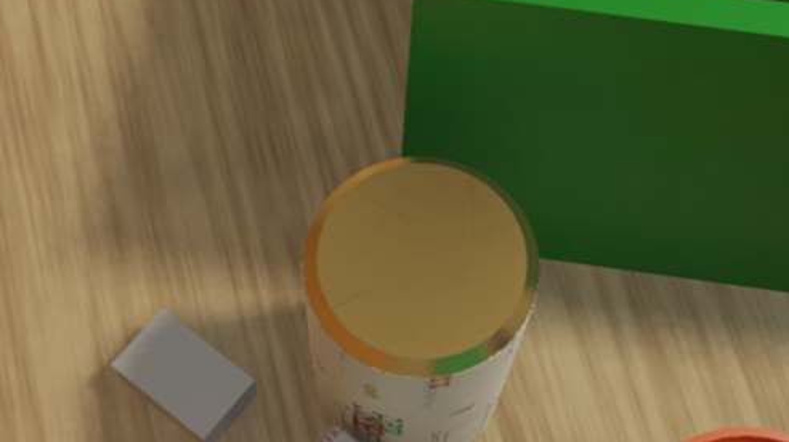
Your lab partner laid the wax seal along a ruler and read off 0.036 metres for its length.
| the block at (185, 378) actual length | 0.044 metres |
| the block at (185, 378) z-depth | 0.468 metres |
